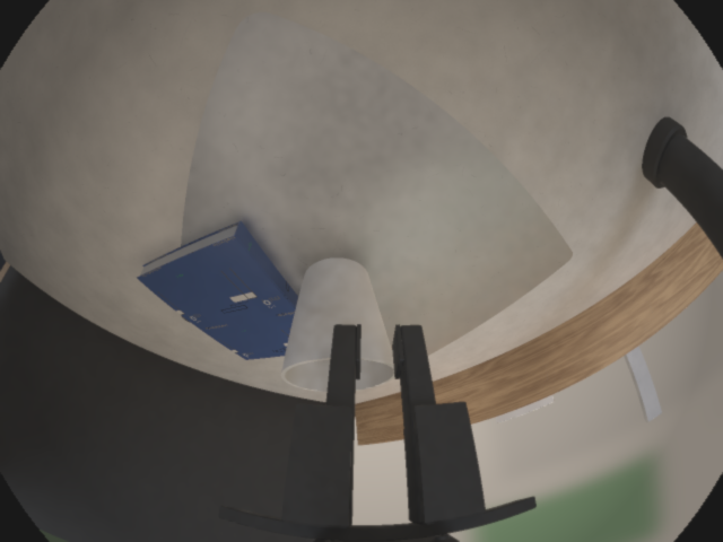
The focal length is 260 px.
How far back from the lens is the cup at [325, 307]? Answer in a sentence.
The cup at [325, 307] sits about 7.3 inches away.
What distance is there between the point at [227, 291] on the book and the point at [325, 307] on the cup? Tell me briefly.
Roughly 4.3 inches.
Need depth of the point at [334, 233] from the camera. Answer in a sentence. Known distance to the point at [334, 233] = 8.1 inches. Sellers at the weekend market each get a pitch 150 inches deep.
The depth is 8.1 inches.
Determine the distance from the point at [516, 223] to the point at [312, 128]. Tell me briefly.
Straight line: 7.7 inches.
